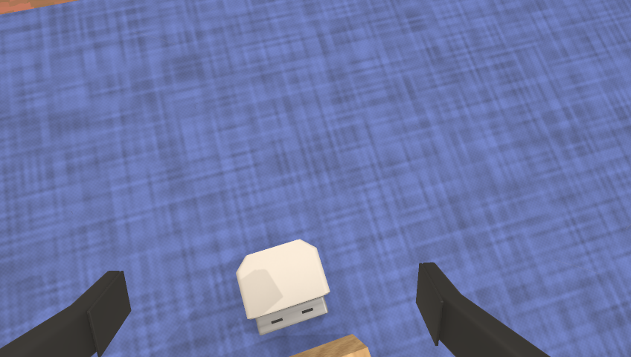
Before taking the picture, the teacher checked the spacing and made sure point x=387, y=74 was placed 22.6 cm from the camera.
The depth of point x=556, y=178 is 21.4 cm.
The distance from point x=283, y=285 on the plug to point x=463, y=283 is 9.4 cm.
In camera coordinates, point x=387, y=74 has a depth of 22.6 cm.
